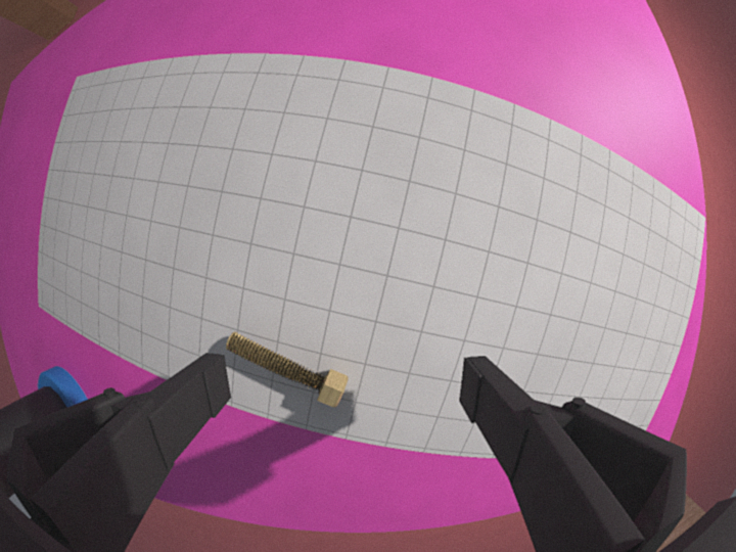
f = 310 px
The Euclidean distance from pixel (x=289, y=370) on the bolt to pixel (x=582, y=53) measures 28.5 cm.
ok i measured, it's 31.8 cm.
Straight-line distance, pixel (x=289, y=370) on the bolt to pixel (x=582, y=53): 31.8 cm.
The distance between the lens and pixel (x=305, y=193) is 17.3 cm.
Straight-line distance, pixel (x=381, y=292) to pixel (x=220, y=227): 11 cm.
